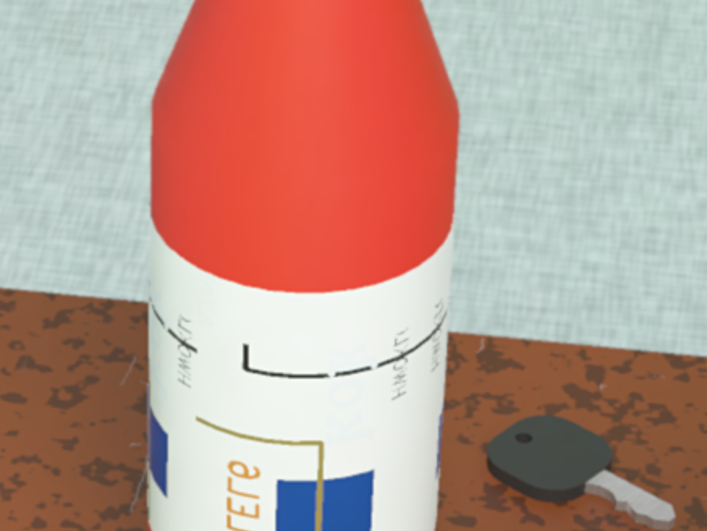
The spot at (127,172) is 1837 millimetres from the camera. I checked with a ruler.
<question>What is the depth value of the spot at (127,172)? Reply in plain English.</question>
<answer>The distance between the lens and the spot at (127,172) is 1837 millimetres.</answer>
